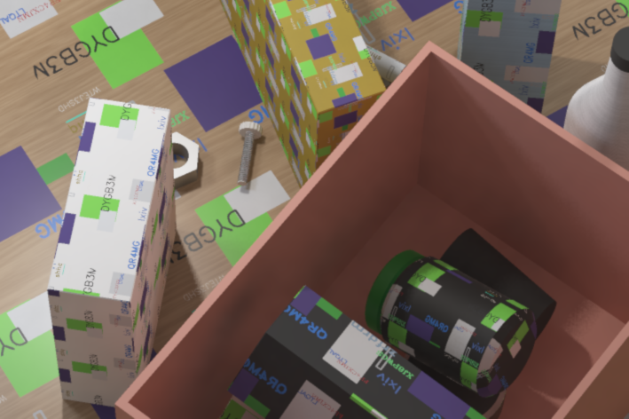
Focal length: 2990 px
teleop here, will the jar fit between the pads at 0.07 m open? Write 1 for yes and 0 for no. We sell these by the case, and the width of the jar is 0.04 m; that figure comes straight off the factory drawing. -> 1.
